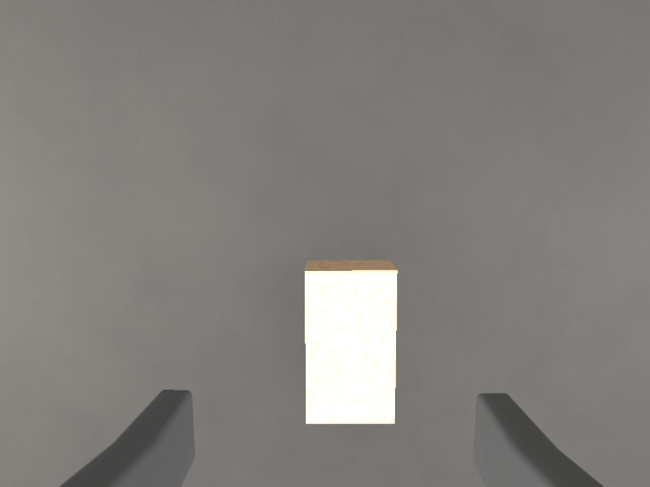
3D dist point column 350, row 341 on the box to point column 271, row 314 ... 44 millimetres
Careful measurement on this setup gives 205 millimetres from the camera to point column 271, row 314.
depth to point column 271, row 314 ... 205 millimetres
